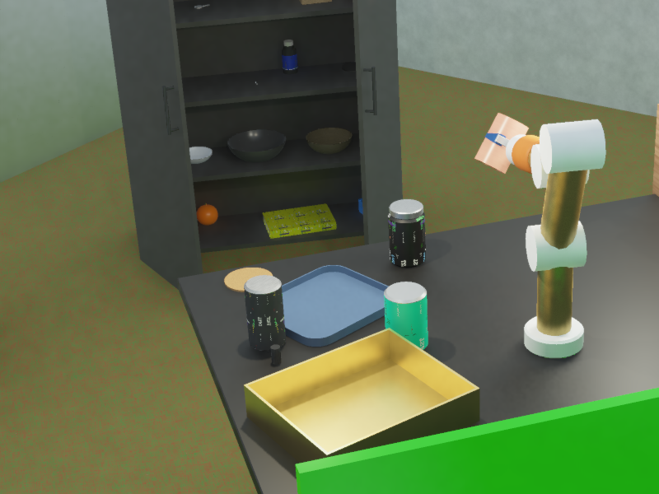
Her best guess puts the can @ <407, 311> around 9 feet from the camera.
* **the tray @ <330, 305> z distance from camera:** 8 feet.
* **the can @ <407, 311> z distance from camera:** 8 feet.
